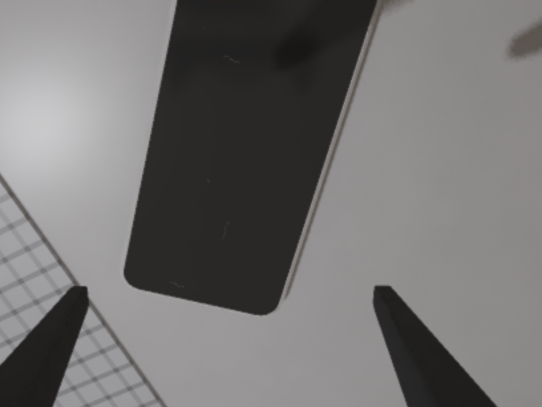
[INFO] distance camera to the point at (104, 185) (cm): 25
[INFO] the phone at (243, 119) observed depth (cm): 23.2
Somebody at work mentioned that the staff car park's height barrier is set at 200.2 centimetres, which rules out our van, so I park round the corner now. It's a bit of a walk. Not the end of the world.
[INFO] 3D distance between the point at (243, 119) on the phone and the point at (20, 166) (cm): 9.9
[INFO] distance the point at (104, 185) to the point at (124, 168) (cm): 1.2
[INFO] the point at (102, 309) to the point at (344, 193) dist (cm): 12.5
